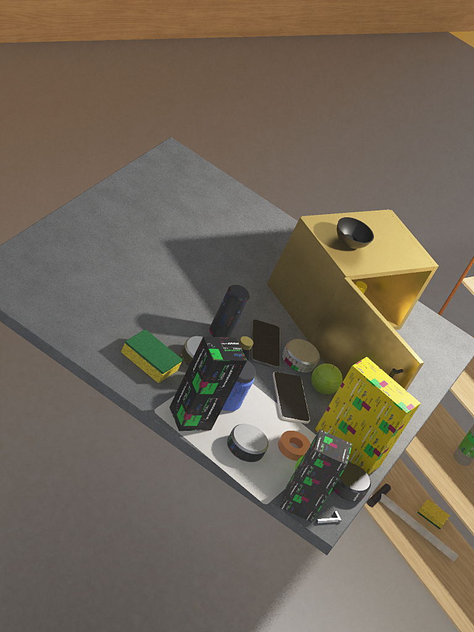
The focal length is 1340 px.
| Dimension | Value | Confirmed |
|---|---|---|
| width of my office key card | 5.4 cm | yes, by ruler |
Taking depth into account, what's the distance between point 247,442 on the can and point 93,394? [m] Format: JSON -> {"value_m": 1.4}
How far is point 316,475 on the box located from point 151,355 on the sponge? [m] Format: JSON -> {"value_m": 0.47}
